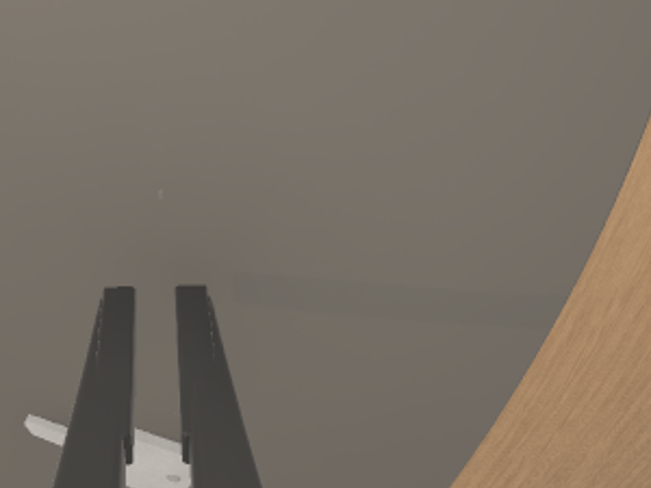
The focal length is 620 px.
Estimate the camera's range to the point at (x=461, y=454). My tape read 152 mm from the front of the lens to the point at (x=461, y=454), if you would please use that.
152 mm.

